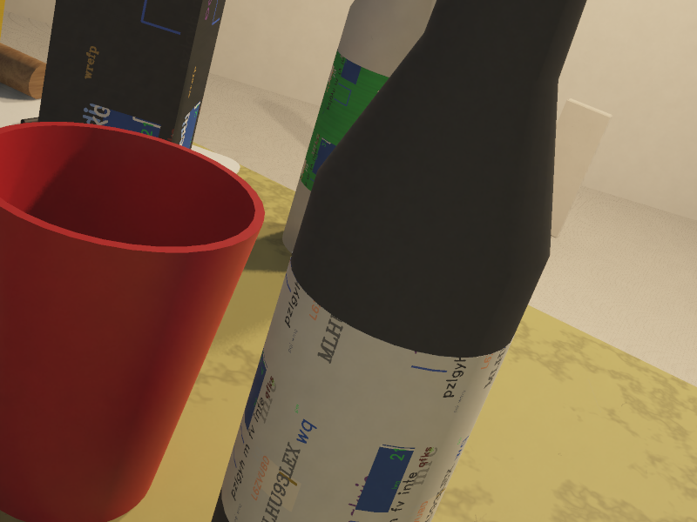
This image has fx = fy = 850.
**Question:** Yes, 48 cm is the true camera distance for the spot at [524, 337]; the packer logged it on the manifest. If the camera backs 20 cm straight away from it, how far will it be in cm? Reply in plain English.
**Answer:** It works out to 68 cm.

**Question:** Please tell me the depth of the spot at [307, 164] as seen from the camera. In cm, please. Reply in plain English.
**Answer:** Depth: 47.4 cm.

